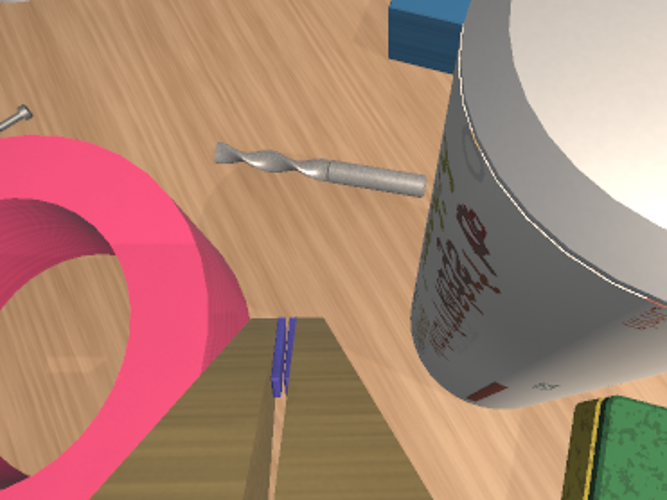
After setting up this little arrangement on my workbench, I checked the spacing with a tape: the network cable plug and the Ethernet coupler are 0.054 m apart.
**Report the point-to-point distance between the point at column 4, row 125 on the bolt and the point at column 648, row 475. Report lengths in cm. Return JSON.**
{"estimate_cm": 24.4}

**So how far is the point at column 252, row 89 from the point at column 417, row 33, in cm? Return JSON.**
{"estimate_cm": 6.6}

